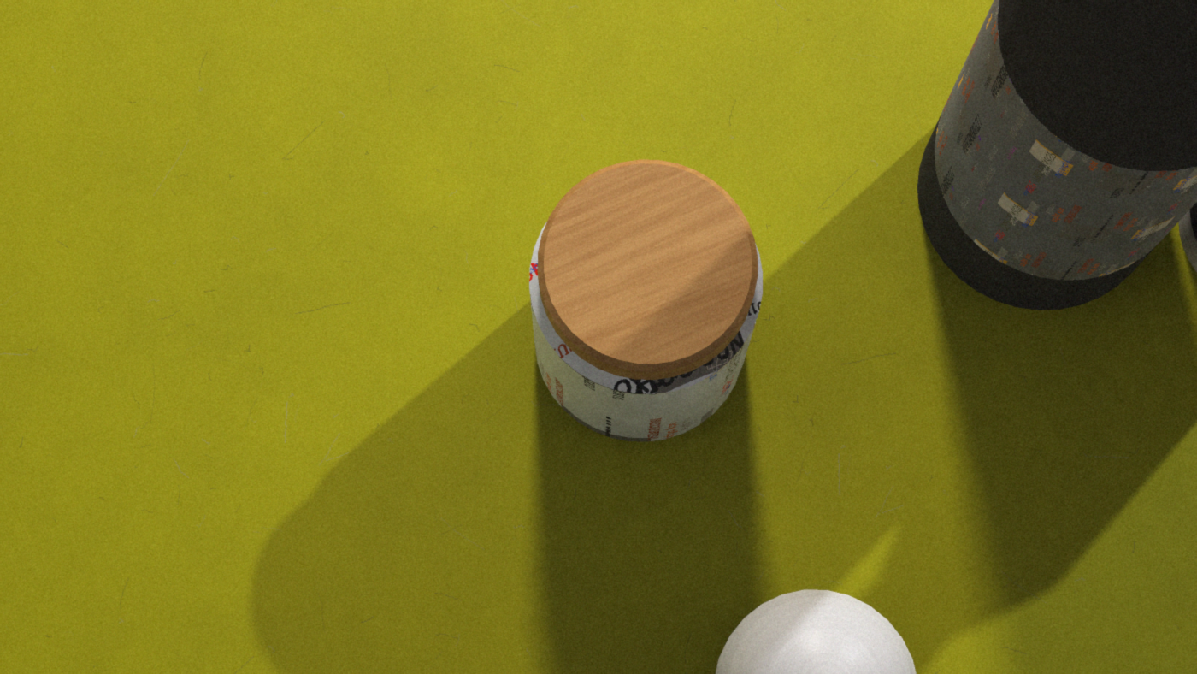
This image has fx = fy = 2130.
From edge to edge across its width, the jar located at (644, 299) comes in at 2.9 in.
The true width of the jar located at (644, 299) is 2.9 in.
